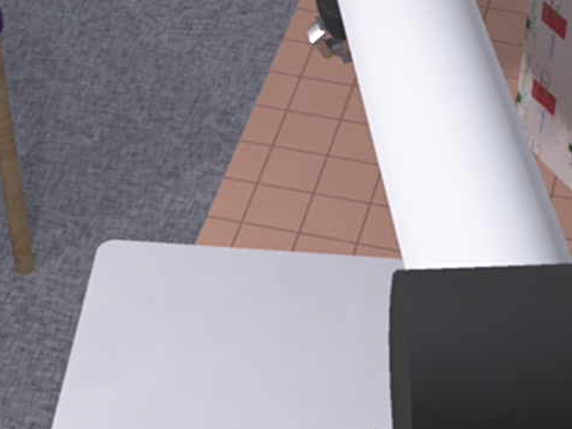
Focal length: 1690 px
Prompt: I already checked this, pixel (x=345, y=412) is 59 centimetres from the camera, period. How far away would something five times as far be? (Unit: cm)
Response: It works out to 295 centimetres.

